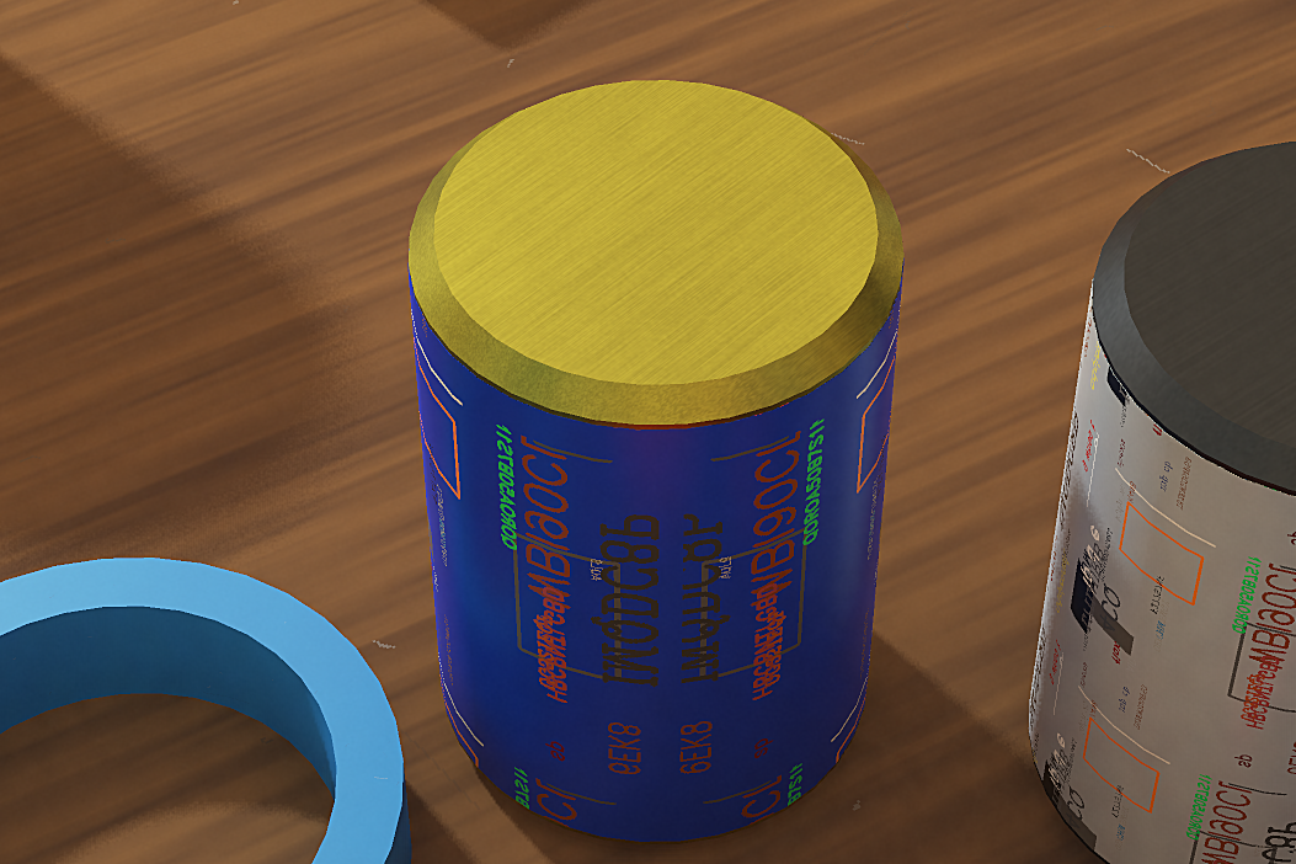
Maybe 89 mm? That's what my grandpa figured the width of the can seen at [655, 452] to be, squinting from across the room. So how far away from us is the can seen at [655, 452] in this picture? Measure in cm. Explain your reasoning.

Physical span ≈ 7.1 cm
Edges: (424, 462), (885, 462)
Span in pixels = 885 − 424 = 461 px
Focal length ≈ 3000 px
Depth = focal length × physical span ÷ span in pixels = 3000 × 7.1 ÷ 461 = 46.2 cm
